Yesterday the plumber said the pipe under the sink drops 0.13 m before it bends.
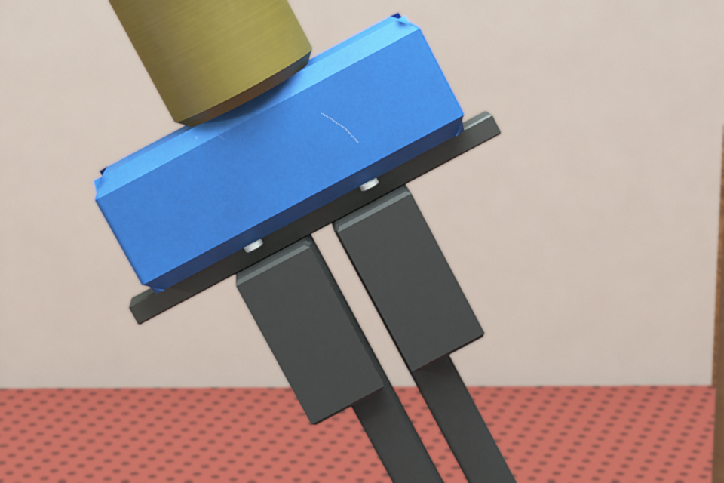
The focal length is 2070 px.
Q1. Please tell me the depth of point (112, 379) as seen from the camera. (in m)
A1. 3.237

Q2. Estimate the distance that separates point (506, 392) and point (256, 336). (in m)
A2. 0.397

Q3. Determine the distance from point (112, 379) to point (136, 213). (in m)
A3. 2.733

